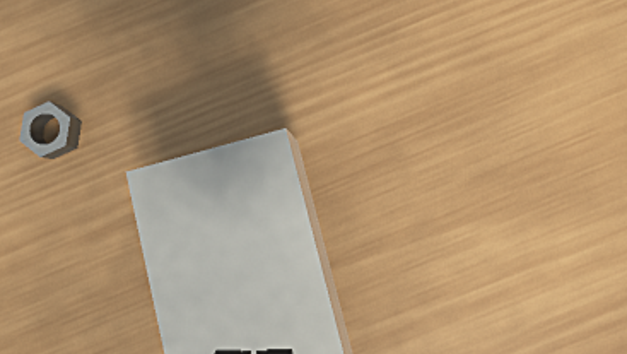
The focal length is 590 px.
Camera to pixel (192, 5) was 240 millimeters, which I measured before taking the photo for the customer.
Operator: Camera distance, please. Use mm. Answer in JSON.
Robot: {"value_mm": 240}
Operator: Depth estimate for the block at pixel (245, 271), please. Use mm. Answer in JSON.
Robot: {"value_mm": 196}
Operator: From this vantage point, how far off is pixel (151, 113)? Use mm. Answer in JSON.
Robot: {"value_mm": 239}
